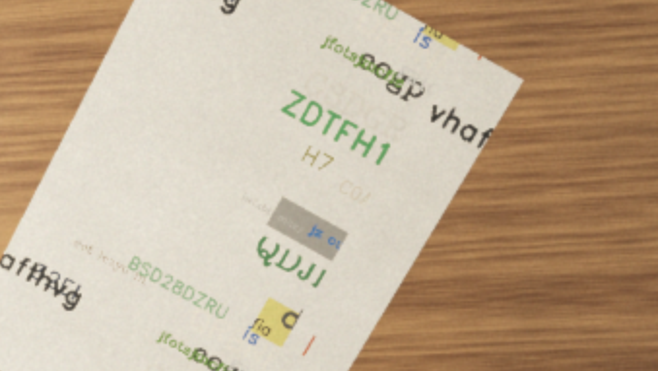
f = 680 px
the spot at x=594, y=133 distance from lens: 40 centimeters
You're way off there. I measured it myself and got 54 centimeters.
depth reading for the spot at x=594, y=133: 54 centimeters
